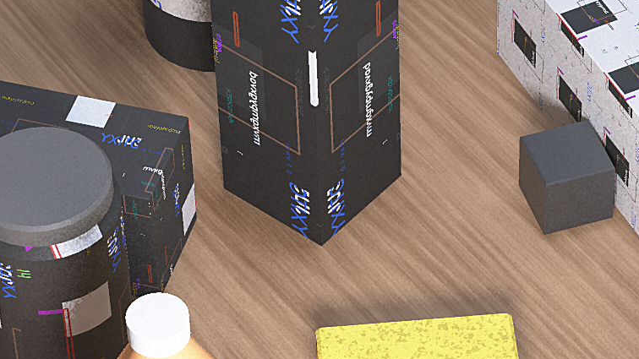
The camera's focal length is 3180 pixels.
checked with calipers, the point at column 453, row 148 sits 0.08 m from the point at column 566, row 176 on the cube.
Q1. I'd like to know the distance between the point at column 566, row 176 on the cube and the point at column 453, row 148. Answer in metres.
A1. 0.08 m

